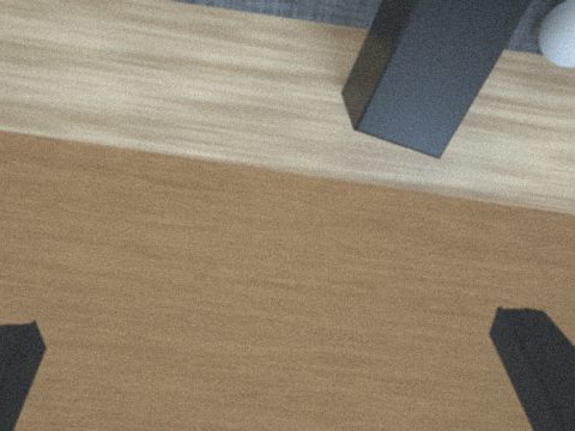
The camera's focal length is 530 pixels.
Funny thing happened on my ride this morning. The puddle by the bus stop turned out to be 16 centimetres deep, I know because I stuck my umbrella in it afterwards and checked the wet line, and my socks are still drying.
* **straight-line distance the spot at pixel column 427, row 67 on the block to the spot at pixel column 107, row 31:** 13 centimetres.
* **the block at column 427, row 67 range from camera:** 19 centimetres.
